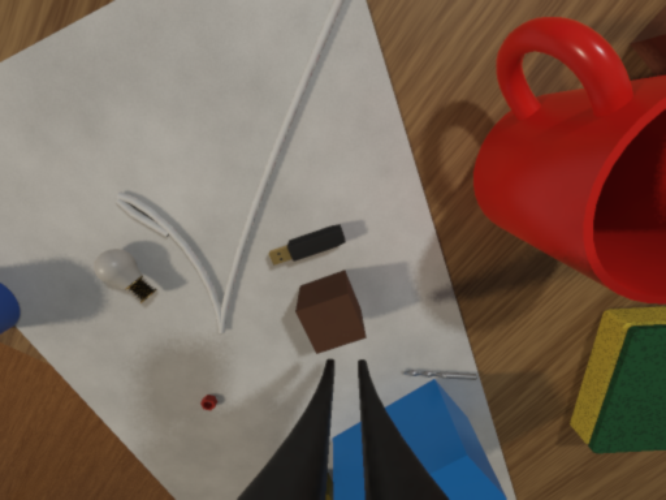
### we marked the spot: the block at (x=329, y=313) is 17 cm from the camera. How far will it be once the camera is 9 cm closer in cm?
That would be 8 cm.

